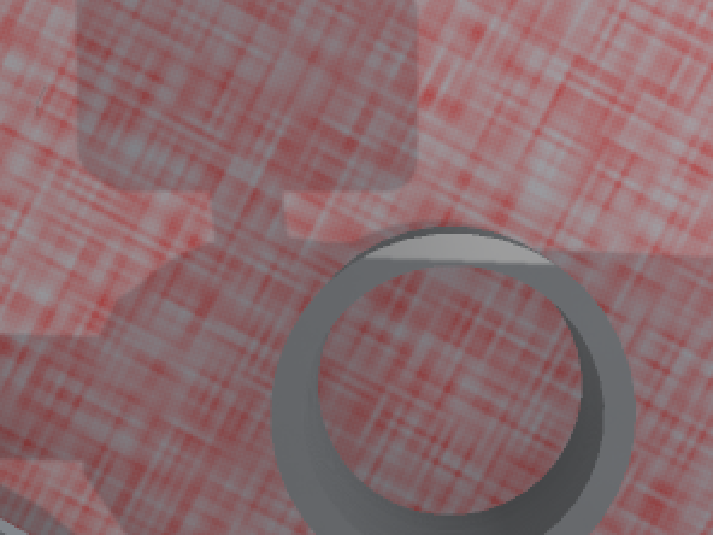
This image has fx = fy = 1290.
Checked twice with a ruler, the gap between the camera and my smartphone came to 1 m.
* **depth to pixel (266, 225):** 0.371 m
